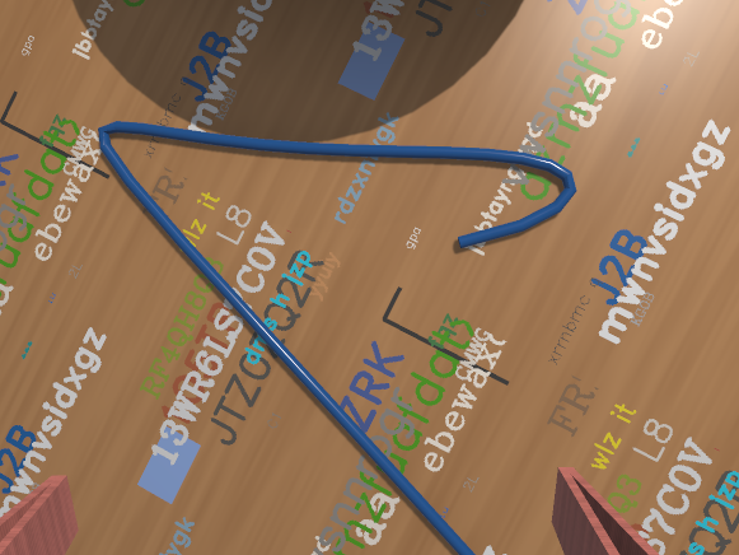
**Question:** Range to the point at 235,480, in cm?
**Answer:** 19.3 cm.

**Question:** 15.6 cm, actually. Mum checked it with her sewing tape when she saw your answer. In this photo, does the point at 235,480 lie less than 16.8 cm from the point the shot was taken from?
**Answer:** Yes.

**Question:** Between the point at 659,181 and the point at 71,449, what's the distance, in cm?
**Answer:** 17.4 cm.

